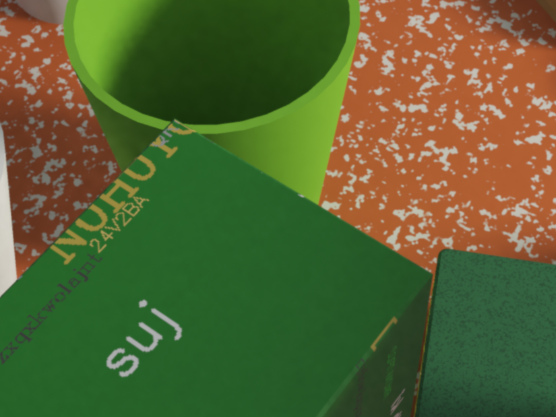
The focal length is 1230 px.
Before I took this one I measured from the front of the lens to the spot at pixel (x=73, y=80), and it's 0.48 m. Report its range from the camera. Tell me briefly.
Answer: That's 0.48 m.
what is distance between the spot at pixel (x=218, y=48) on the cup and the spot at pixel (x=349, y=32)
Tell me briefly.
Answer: I get 0.08 m.
